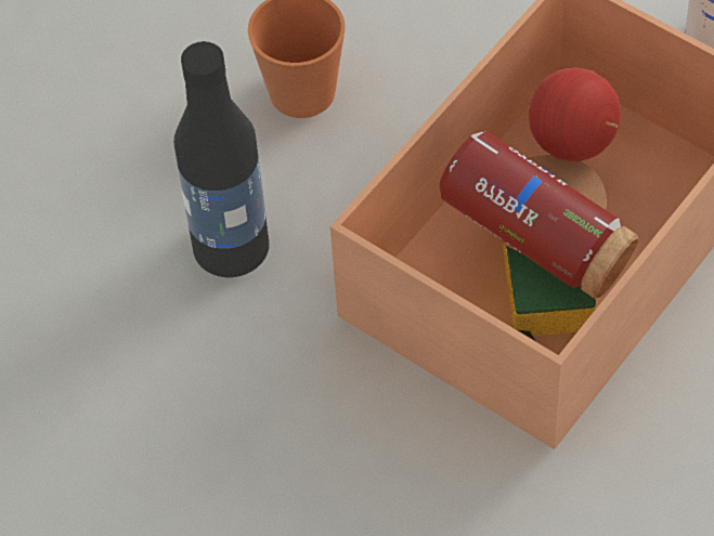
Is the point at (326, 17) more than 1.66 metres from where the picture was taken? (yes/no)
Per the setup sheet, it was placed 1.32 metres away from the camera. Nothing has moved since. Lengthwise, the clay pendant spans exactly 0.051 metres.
No.
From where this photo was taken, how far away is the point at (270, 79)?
Roughly 1.31 metres.
